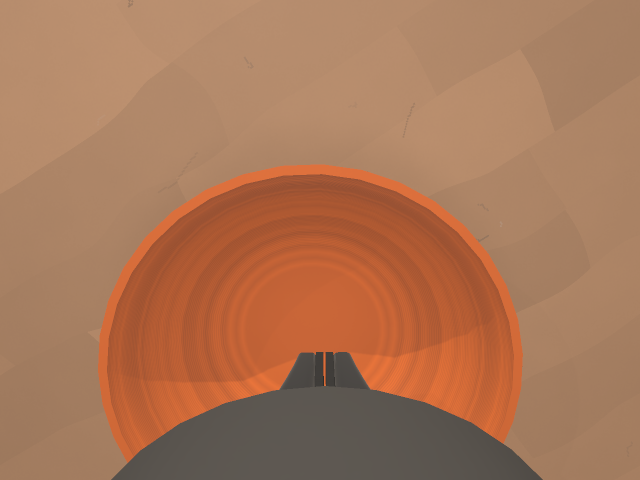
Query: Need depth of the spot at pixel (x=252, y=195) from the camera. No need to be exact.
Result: 13 cm.
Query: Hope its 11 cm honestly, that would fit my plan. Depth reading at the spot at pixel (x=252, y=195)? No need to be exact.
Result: 13 cm.
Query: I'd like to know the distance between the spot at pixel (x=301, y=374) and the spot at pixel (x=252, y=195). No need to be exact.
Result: 6 cm.
